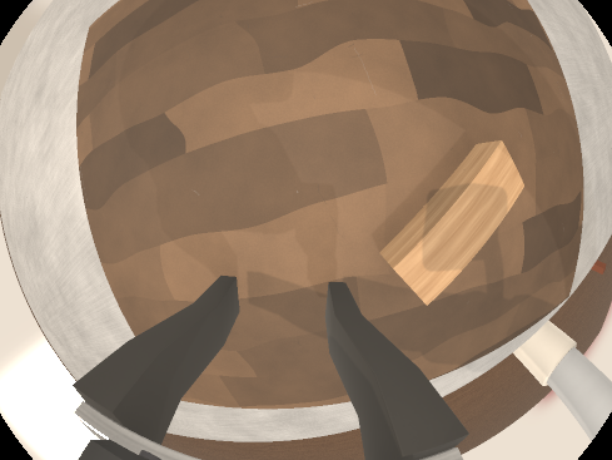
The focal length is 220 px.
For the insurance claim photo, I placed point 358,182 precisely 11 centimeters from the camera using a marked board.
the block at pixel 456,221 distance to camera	8.9 centimeters
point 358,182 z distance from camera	11 centimeters
